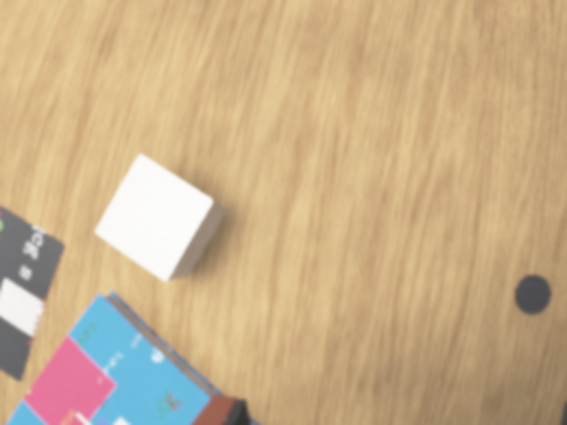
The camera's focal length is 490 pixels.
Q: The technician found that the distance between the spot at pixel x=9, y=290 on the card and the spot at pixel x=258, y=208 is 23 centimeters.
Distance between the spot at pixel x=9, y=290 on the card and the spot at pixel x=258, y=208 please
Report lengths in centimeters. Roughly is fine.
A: 23 centimeters
